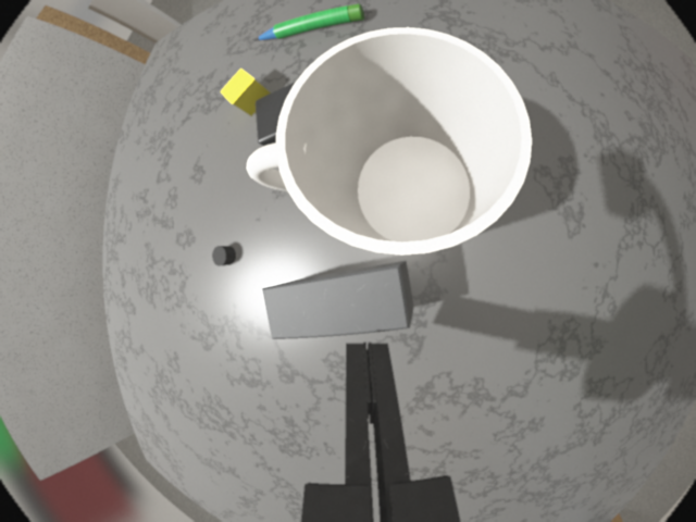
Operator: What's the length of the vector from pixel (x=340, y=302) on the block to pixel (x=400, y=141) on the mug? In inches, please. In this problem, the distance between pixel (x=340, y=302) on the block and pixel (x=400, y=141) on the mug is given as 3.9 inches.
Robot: 3.9 inches
